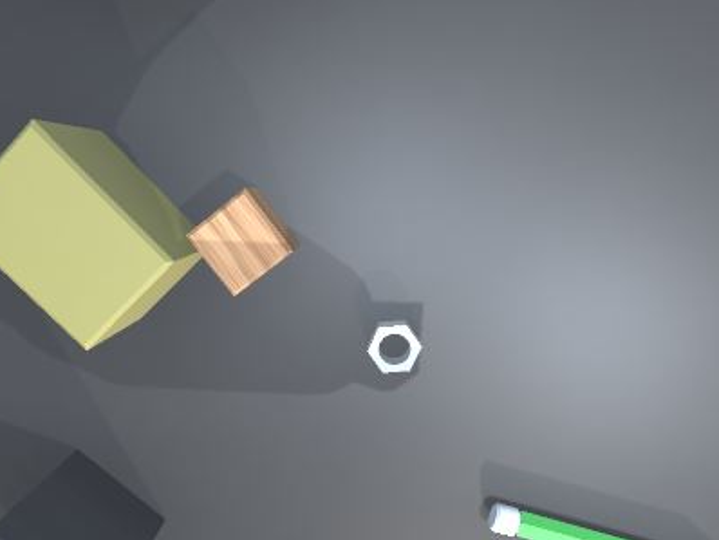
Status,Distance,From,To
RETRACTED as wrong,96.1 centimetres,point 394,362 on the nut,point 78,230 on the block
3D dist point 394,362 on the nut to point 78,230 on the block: 10.8 centimetres.
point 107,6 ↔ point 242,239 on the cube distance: 8.8 centimetres.
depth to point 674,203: 21.4 centimetres.
